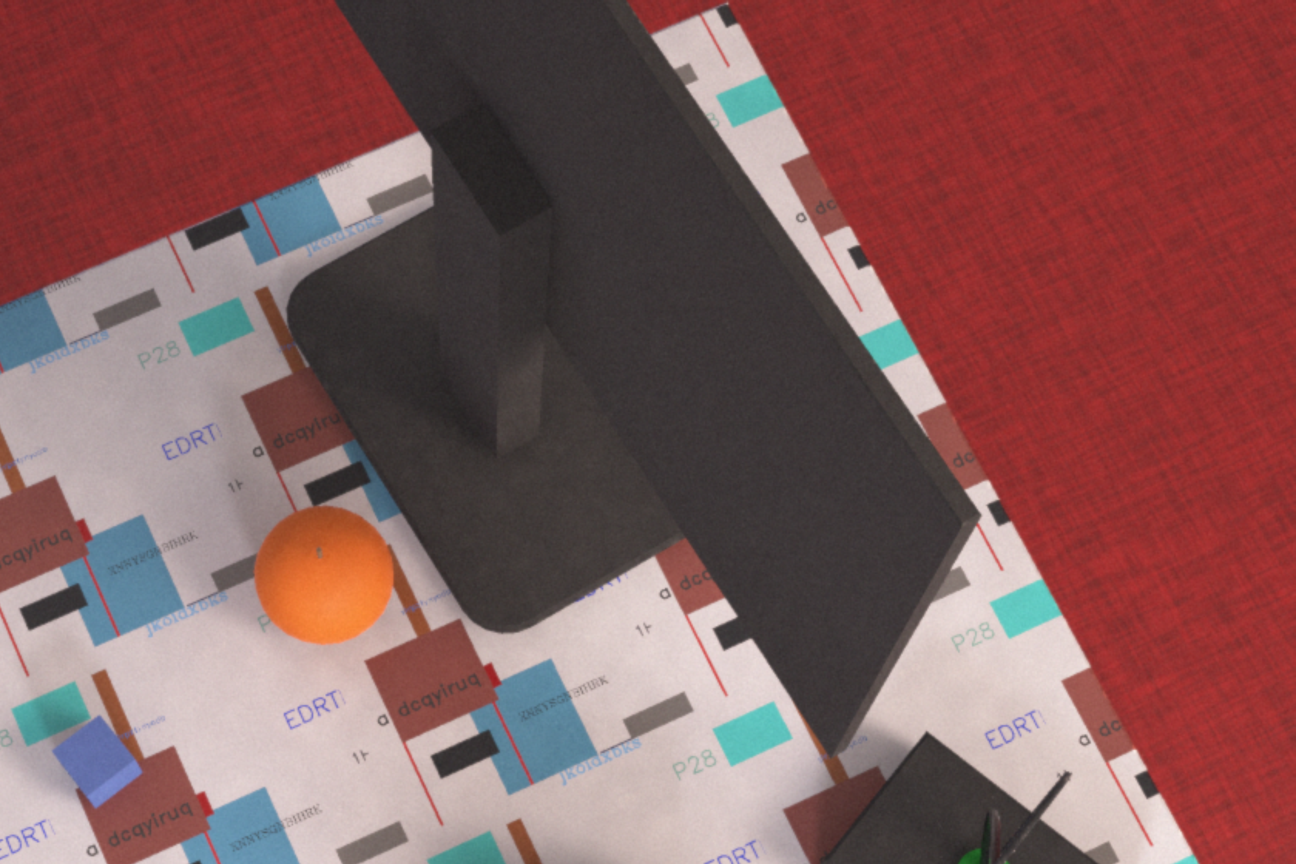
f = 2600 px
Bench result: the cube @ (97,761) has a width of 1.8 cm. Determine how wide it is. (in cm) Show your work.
Actual size = 1.8 cm (given)
No estimate is needed, so the answer is 1.8 cm.
